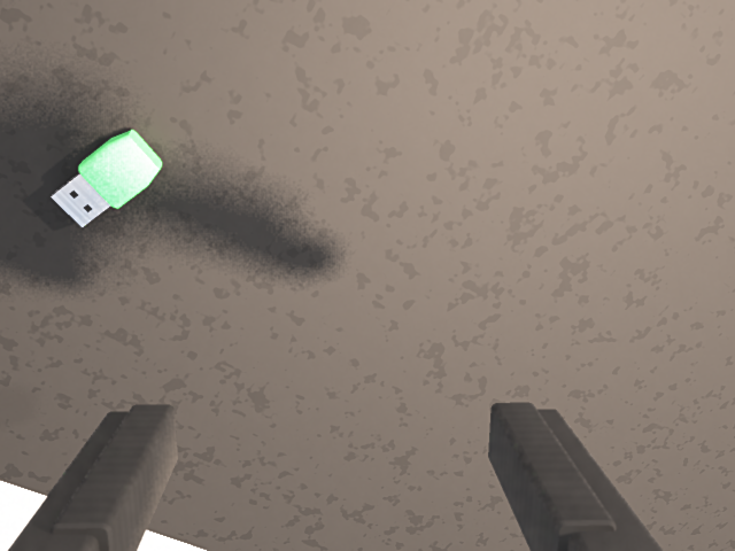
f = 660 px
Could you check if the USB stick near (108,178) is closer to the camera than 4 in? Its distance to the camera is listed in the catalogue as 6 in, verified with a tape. No
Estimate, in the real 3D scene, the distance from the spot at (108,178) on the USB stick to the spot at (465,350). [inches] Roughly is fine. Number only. 4
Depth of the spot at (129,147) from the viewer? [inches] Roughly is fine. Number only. 6
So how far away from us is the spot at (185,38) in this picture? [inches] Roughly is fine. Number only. 6
